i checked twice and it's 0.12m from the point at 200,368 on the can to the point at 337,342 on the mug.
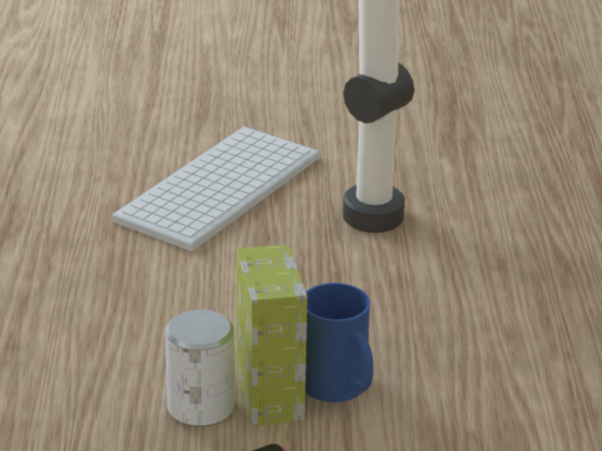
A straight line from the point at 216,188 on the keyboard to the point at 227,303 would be 0.19m long.
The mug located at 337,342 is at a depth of 1.41m.
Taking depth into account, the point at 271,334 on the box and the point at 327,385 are 0.1m apart.
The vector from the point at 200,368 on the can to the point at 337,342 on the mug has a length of 0.12m.
